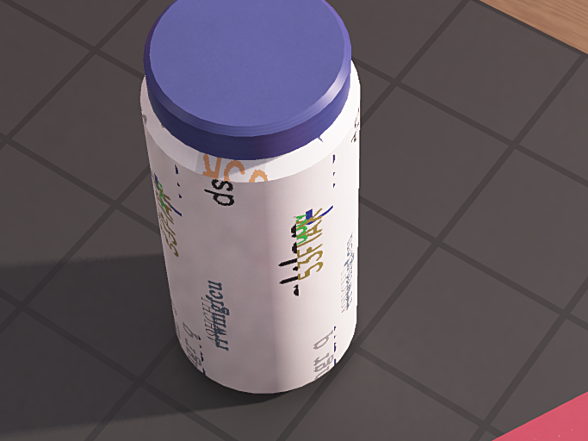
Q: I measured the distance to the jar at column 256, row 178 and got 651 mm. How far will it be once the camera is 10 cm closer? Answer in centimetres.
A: It works out to 55.1 cm.
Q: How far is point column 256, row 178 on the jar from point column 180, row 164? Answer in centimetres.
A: I get 3 cm.
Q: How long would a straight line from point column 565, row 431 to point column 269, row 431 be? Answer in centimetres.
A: Straight line: 14.3 cm.
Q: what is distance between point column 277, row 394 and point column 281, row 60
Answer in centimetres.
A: Straight line: 20.7 cm.
